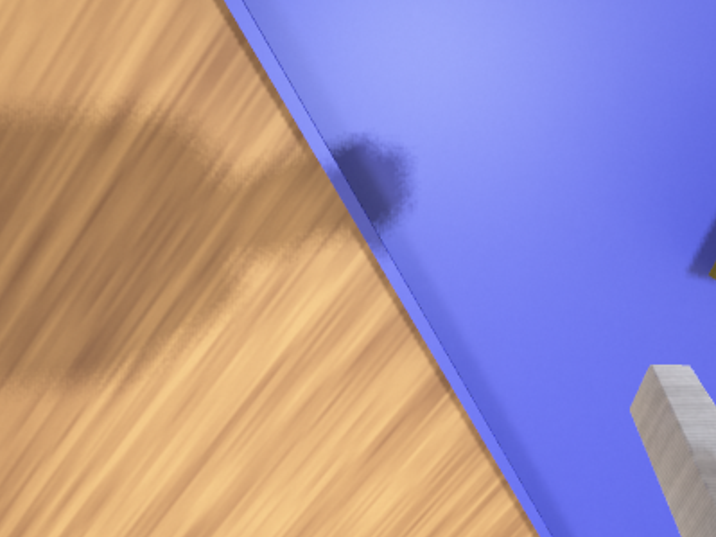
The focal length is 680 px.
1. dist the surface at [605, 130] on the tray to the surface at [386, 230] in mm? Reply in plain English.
In the real scene, the surface at [605, 130] on the tray and the surface at [386, 230] are separated by 65 millimeters, point to point.
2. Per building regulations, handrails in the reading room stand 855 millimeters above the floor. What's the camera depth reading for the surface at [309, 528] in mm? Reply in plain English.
Relative to the camera, the surface at [309, 528] sits at a depth of 233 millimeters.
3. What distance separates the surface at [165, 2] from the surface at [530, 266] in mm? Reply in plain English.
Straight-line distance, the surface at [165, 2] to the surface at [530, 266]: 122 millimeters.
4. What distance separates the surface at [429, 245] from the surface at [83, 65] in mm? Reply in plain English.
In the real scene, the surface at [429, 245] and the surface at [83, 65] are separated by 101 millimeters, point to point.
